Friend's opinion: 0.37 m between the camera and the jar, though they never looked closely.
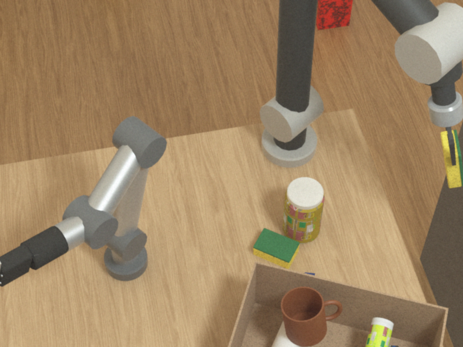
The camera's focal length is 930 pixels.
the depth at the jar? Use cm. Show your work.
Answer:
Physical span ≈ 8.5 cm
Opposite edges: (284, 208), (322, 211)
Span in the image = √((322 - 284)² + (211 - 208)²) = 38 px
Depth = focal length × physical span / span in the image = 930 × 8.5 / 38 = 208.0 cm
